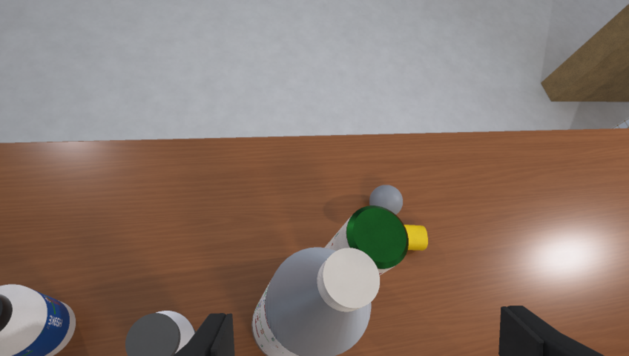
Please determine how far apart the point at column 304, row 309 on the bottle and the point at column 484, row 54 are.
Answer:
about 2120 mm
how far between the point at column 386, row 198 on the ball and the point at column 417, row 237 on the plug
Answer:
about 58 mm
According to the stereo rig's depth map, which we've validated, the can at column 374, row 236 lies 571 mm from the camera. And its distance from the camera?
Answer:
571 mm
